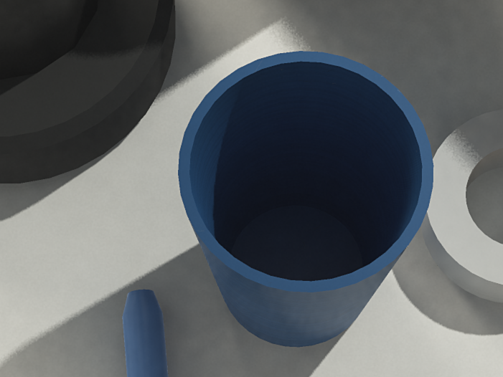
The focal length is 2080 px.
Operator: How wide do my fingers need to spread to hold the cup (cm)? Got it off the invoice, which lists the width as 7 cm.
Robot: 7 cm
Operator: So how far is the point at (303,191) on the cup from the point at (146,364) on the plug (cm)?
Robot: 8 cm
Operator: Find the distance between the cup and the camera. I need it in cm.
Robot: 66 cm
